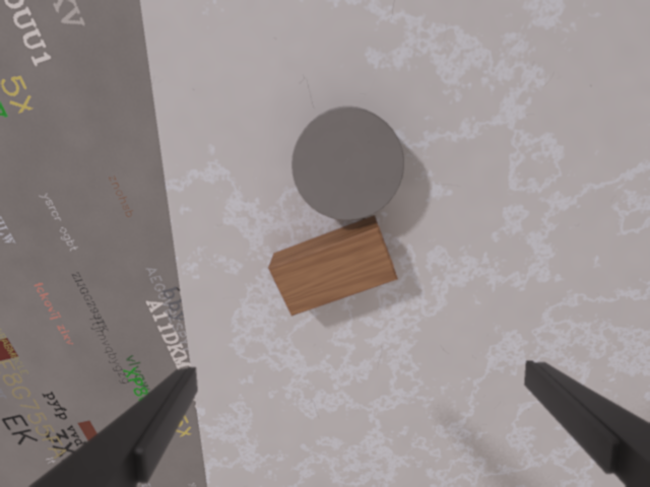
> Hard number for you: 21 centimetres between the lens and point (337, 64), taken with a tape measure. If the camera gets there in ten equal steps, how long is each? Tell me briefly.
That comes to 2.1 centimetres.
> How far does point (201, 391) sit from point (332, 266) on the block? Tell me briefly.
13.5 centimetres
